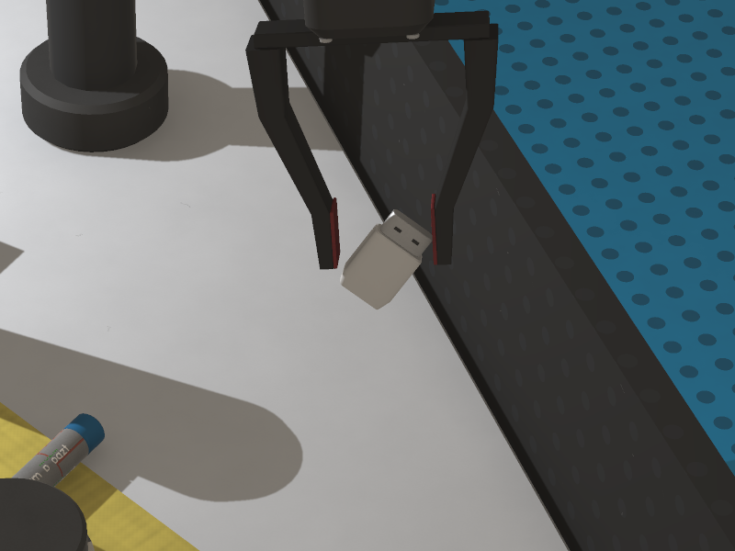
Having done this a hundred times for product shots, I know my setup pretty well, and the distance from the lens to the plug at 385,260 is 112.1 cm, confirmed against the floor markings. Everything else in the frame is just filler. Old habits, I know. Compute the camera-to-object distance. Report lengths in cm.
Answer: 112.1 cm
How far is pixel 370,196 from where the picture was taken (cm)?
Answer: approximately 166.7 cm
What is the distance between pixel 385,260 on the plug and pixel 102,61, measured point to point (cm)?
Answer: approximately 56.3 cm
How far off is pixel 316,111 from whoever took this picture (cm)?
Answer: approximately 170.6 cm
